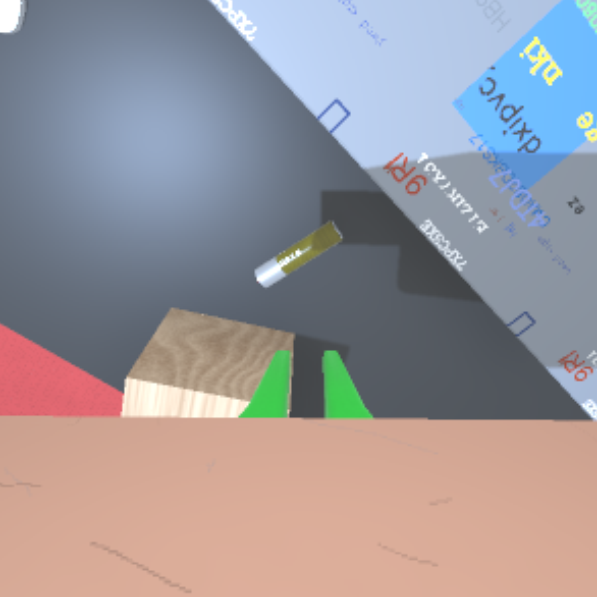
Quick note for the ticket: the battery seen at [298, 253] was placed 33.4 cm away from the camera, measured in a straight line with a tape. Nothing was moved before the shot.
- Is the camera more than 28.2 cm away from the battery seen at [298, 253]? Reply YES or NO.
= YES
